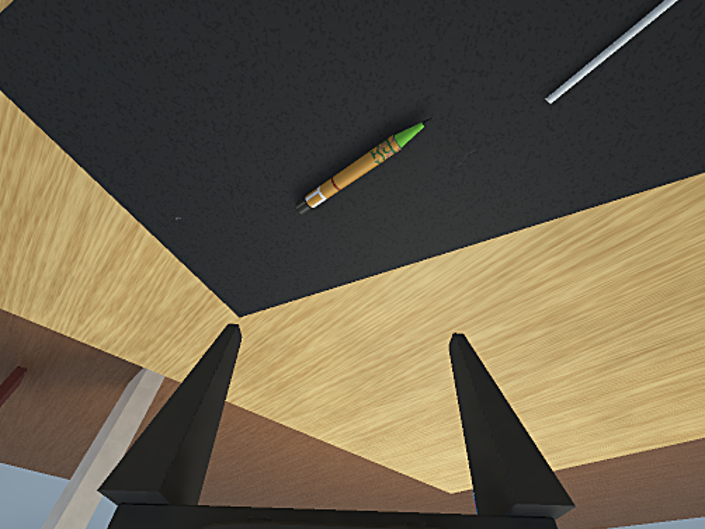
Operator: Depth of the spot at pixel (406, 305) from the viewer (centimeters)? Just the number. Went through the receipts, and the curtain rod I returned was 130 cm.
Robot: 29.5
